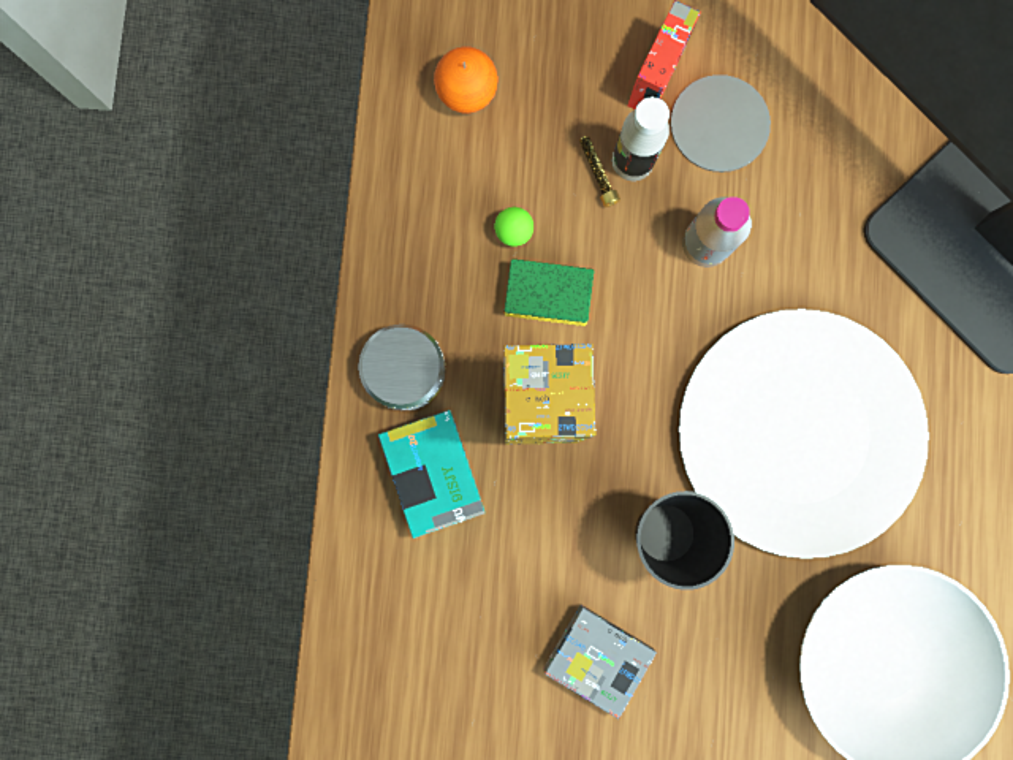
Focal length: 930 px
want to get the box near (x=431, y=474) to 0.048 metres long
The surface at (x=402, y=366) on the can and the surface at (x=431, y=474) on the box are 0.11 metres apart.
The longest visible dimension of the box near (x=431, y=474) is 0.106 metres.
